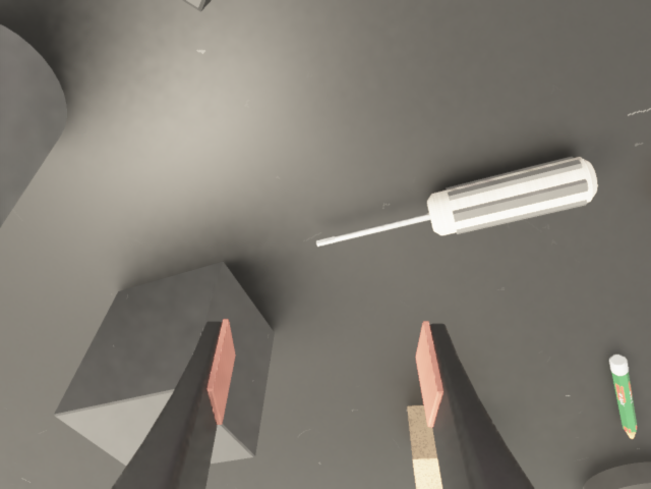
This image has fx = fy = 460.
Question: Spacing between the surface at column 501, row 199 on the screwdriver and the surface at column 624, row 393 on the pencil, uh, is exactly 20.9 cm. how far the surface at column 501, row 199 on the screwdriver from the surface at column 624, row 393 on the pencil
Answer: 20.9 cm

